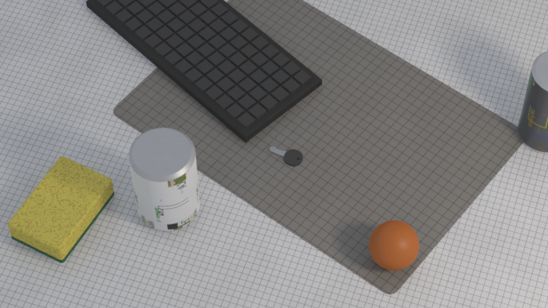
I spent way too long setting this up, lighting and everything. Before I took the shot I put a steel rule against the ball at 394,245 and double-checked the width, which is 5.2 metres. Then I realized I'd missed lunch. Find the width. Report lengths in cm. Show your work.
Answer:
5.2 metres can't be right, so I'll go by the picture.
Depth ≈ 159.0 cm
Edges: (376, 262), (411, 227)
Size in the image = √((411 − 376)² + (262 − 227)²) = 49 px
Focal length ≈ 1420 px
Actual size = depth × size in the image / focal length = 159.0 × 49 / 1420 = 5.5 cm
